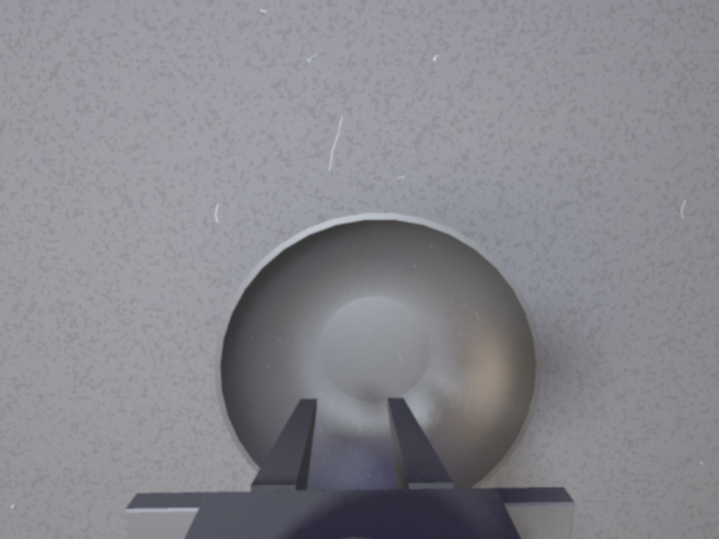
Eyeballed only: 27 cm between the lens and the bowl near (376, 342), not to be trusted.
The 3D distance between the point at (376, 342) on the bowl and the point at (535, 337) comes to 9 cm.
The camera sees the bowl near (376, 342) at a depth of 24 cm.
